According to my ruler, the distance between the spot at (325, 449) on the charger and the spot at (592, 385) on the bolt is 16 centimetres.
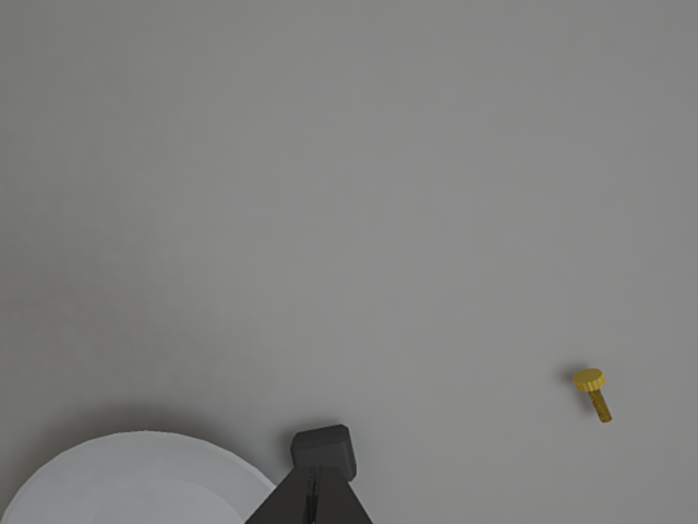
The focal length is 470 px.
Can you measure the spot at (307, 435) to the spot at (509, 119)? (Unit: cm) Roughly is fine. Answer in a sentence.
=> As the crow flies, the spot at (307, 435) to the spot at (509, 119) is 22 centimetres.
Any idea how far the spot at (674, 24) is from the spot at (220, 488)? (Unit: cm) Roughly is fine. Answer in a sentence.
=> A straight line from the spot at (674, 24) to the spot at (220, 488) would be 38 centimetres long.
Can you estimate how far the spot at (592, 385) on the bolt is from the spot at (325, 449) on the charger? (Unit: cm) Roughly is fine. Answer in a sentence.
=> Taking depth into account, the spot at (325, 449) on the charger and the spot at (592, 385) on the bolt are 16 centimetres apart.
